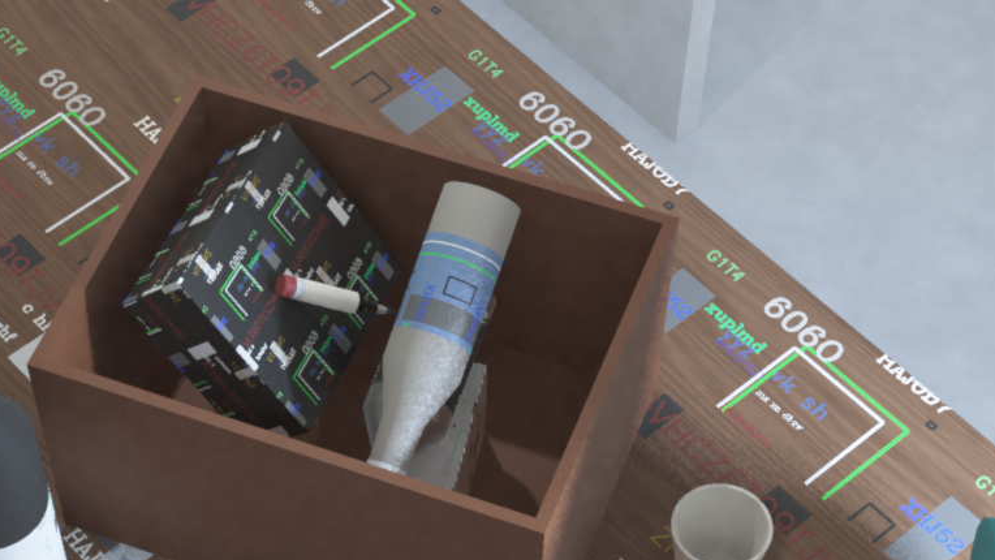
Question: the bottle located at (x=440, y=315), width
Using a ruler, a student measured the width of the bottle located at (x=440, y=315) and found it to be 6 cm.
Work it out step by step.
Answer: True size = 6.0 cm (from the question)
There's nothing to calculate: the width is 6.0 cm.
